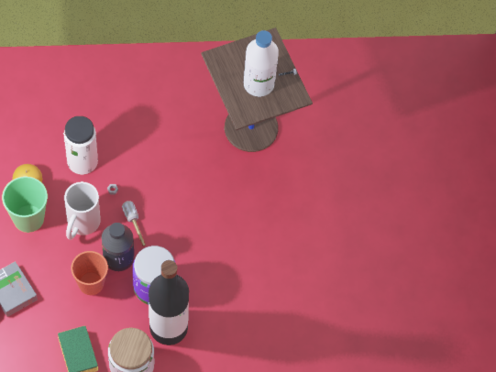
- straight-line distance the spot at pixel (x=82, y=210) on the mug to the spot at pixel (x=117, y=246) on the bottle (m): 0.18
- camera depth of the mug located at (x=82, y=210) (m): 3.3
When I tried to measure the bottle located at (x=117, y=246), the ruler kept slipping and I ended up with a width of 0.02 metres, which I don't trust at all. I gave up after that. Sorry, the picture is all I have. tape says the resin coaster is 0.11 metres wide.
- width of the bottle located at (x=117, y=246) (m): 0.06
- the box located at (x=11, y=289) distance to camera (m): 3.2
